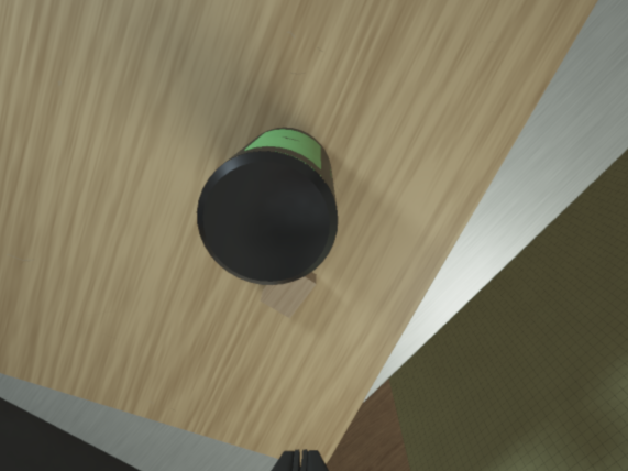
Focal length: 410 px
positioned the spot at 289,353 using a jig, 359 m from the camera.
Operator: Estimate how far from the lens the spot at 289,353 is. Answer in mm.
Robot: It looks closer to 359 millimeters, so I'd double-check that 359 m.
